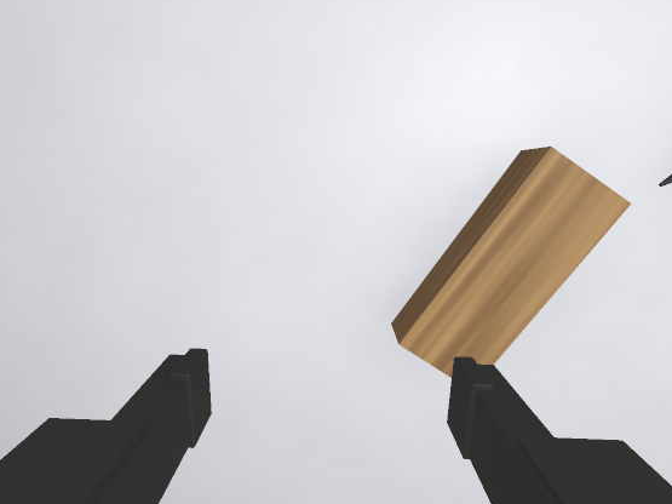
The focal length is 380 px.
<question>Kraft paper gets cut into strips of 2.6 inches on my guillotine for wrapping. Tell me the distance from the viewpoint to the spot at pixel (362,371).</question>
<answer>Approximately 7.5 inches</answer>
